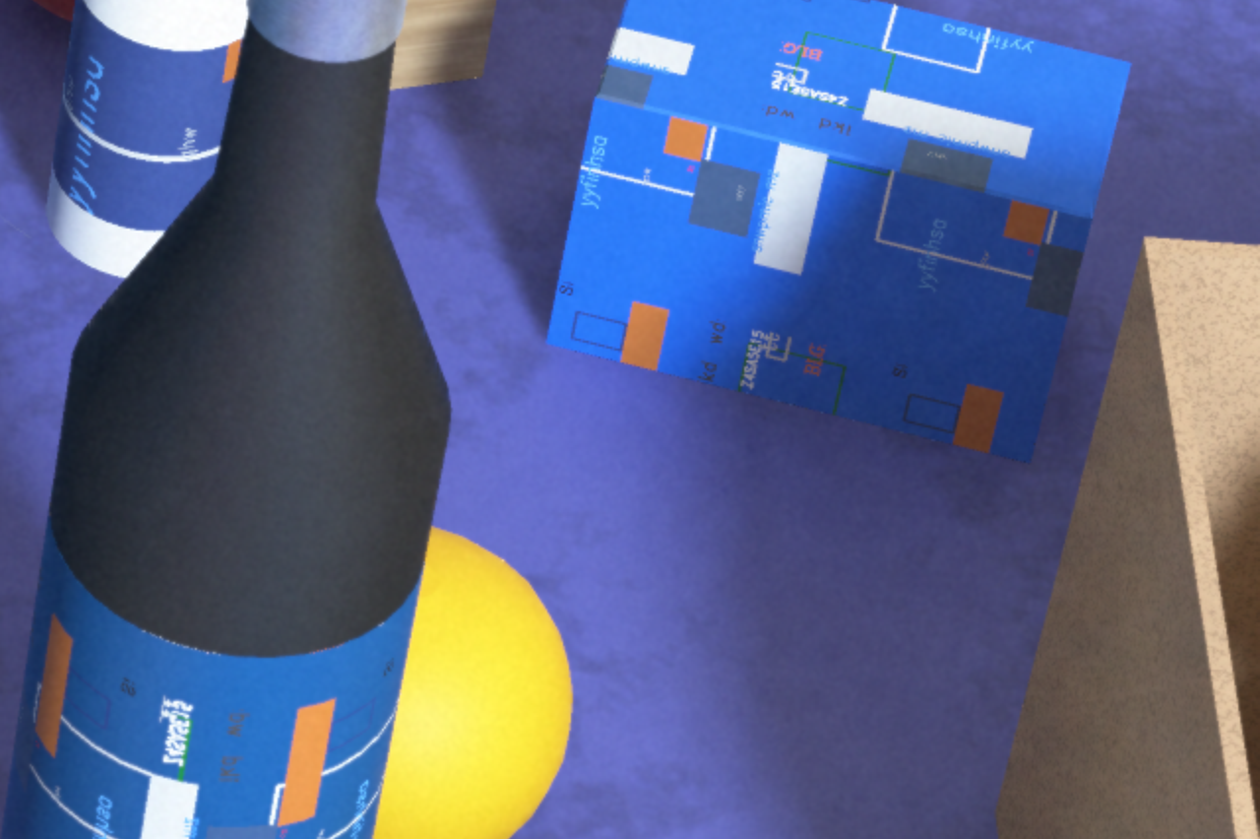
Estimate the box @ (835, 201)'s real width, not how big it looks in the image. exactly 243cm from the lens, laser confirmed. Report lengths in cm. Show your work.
Distance from the camera = 243.0 cm (as stated)
Opposite edges: (588, 141), (1079, 263)
Span in the image = sqrt((1079 - 588)**2 + (263 - 141)**2) = 506 px
Focal length ~ 8610 px
True span = distance from the camera * span in the image / focal length = 243.0 * 506 / 8610 = 14.3 cm
